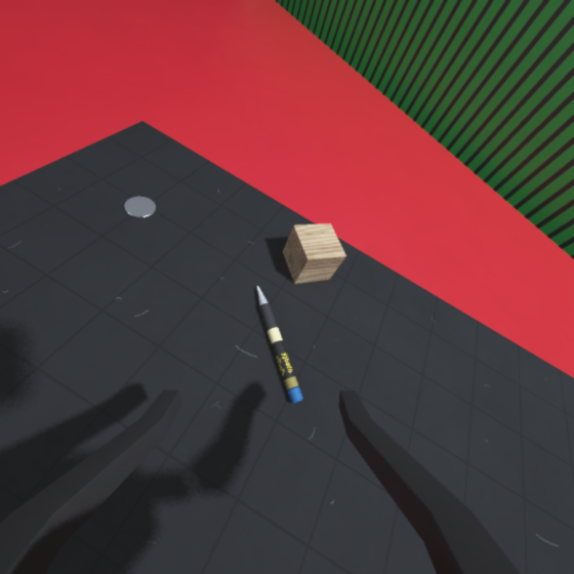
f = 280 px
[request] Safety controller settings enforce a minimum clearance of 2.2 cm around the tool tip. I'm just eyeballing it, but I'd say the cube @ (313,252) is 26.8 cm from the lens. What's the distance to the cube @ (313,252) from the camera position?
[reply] Approximately 22.6 cm
